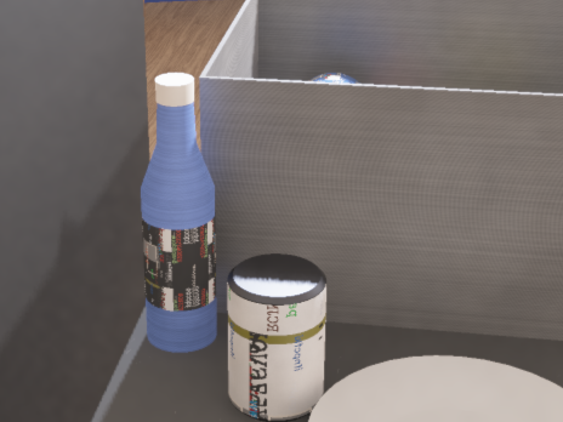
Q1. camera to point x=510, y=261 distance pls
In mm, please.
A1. 944 millimeters

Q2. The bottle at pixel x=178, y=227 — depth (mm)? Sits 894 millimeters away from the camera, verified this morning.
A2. 894 millimeters

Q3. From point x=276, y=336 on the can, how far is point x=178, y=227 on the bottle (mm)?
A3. 132 millimeters

